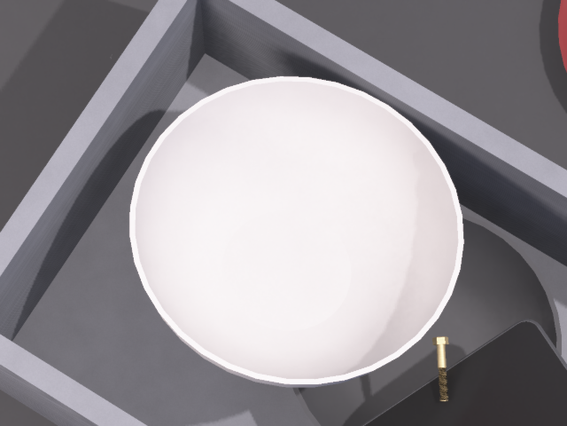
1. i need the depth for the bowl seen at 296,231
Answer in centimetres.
Around 122.1 cm
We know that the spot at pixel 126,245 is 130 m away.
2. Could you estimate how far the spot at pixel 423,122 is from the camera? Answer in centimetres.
Around 118.8 cm
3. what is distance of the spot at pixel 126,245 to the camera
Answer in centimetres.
That 130 m doesn't fit this picture. I'd estimate 127.3 cm.
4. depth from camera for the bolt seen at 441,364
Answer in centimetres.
Around 117.2 cm
